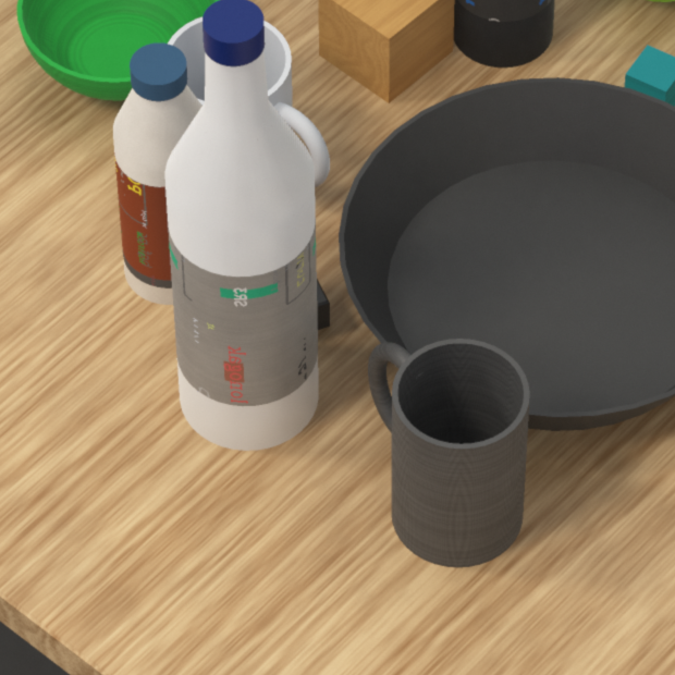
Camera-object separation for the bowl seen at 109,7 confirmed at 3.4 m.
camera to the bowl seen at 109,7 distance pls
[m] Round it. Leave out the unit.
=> 3.4
